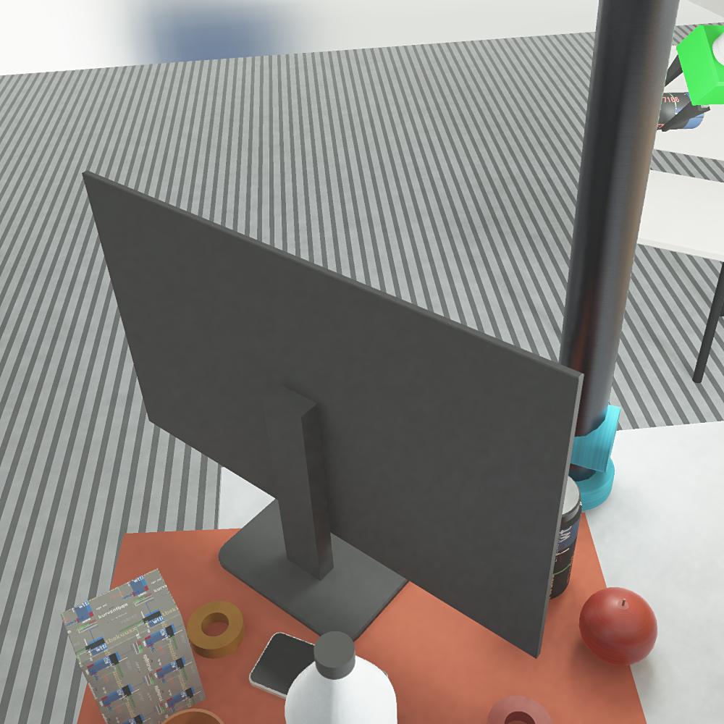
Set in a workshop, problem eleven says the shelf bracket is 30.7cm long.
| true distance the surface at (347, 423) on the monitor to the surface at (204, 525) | 148.4cm |
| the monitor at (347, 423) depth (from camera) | 86.7cm |
